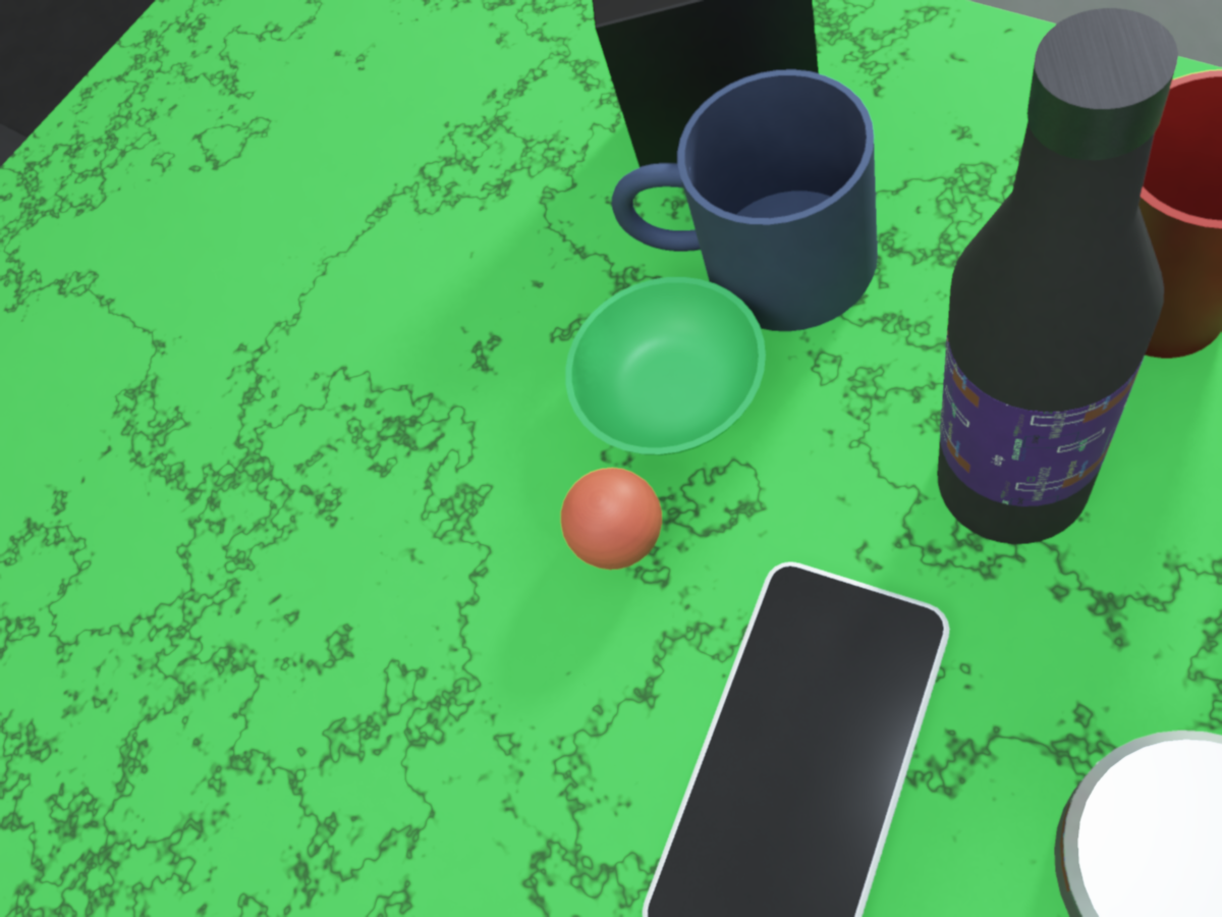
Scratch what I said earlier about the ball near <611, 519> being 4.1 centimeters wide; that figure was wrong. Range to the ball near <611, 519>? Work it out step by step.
True size ≈ 4.1 cm
Opposite edges: (561, 518), (661, 518)
Apparent size = 661 - 561 = 100 px
Focal length ≈ 1090 px
Depth = focal length × true size / apparent size = 1090 × 4.1 / 100 = 44.7 cm
